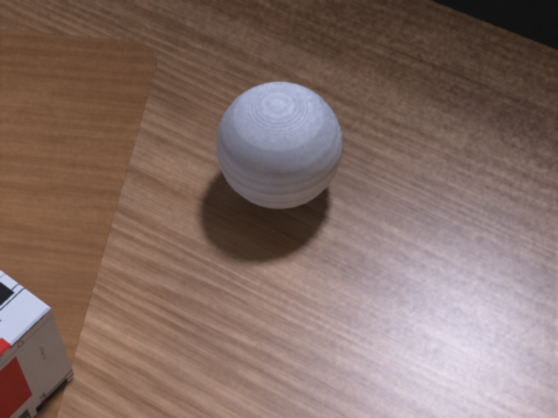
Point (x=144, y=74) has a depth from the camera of 59 centimeters.
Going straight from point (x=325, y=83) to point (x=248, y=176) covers 10 centimeters.
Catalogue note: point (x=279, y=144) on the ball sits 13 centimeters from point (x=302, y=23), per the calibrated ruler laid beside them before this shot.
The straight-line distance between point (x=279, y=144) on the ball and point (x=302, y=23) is 13 centimeters.
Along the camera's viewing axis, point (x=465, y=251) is 52 centimeters out.
